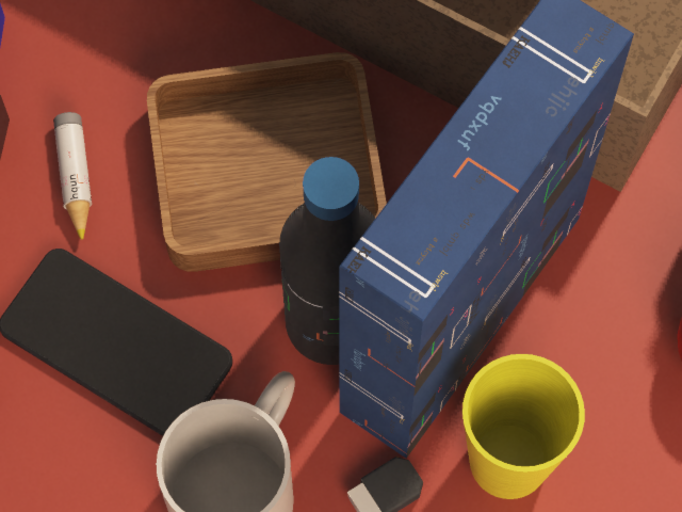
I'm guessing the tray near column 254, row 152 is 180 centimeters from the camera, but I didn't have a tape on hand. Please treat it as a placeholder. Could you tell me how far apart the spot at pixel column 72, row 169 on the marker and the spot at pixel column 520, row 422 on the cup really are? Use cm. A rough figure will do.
The spot at pixel column 72, row 169 on the marker and the spot at pixel column 520, row 422 on the cup are 33 centimeters apart.
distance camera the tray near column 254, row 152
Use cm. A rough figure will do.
The range from the camera to the tray near column 254, row 152 is 136 centimeters.
